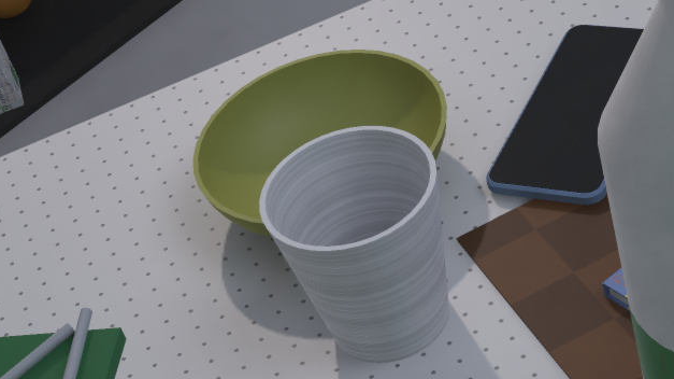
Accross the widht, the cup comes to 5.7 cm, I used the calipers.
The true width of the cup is 5.7 cm.
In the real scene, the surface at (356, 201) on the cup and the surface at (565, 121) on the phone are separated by 10.4 cm, point to point.
